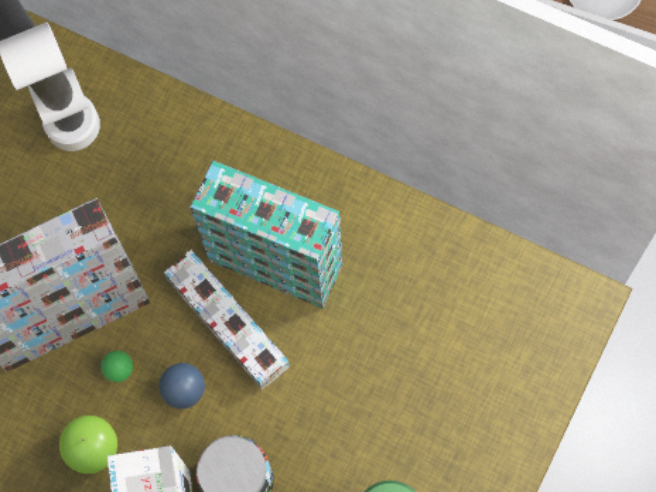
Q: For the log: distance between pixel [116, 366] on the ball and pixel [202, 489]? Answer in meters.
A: 0.2 m
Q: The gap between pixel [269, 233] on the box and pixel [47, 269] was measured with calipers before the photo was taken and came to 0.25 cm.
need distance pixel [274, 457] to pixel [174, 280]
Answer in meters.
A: 0.25 m
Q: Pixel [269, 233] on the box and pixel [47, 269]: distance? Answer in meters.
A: About 0.25 m, going by the photo. Is 0.25 cm a typo?
